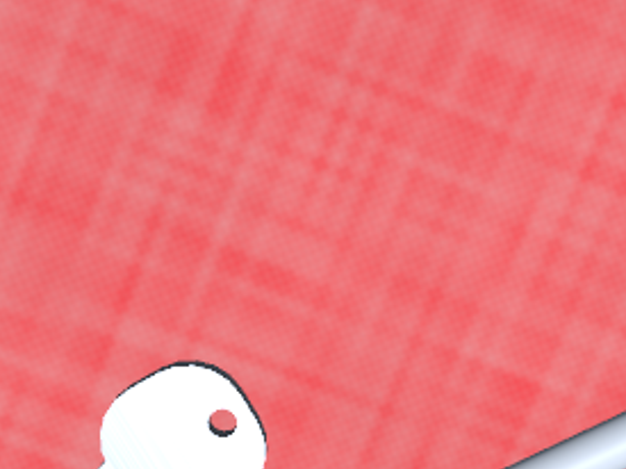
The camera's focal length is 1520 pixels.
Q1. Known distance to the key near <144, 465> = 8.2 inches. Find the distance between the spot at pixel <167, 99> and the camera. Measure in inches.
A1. 8 inches

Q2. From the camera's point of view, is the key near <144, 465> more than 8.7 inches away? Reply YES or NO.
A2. NO

